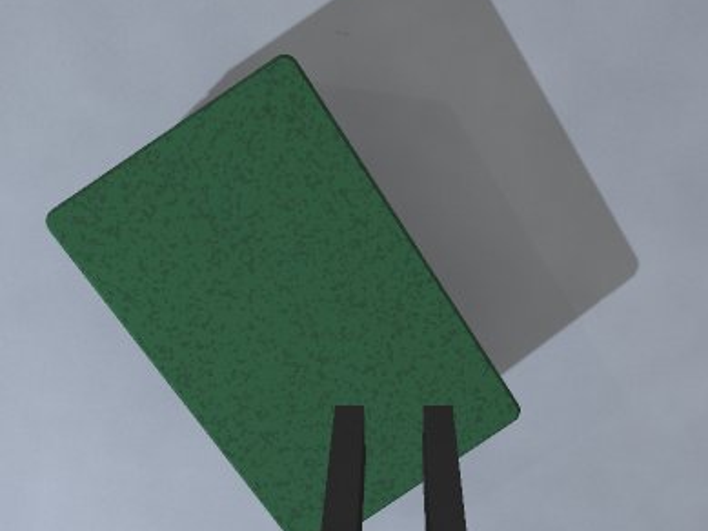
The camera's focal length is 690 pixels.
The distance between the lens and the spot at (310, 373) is 0.166 m.
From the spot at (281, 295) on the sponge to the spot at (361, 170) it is 0.035 m.
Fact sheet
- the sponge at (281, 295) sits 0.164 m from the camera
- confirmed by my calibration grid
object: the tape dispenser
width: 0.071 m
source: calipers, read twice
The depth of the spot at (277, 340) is 0.165 m.
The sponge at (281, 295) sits 0.164 m from the camera.
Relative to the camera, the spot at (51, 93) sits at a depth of 0.19 m.
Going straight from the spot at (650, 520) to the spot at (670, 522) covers 0.007 m.
